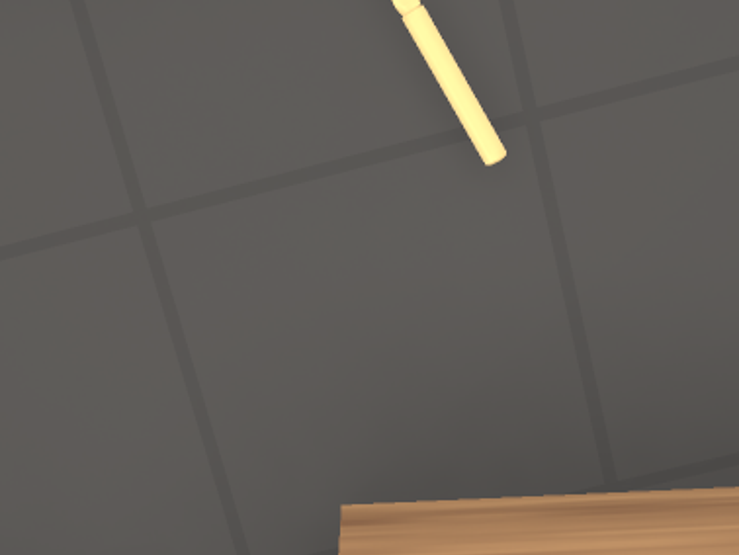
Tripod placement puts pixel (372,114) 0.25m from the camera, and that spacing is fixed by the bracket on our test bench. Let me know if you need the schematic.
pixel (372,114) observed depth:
0.25m.
